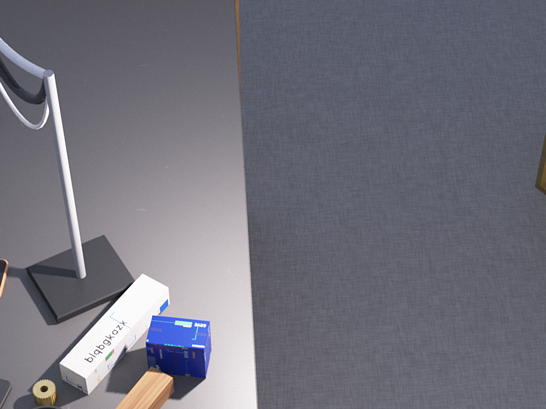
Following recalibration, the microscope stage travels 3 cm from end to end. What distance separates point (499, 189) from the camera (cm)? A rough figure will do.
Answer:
Estimated at 324 cm.
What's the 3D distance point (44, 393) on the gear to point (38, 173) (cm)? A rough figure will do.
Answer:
About 43 cm apart.
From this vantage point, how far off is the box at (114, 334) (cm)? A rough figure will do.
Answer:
194 cm.
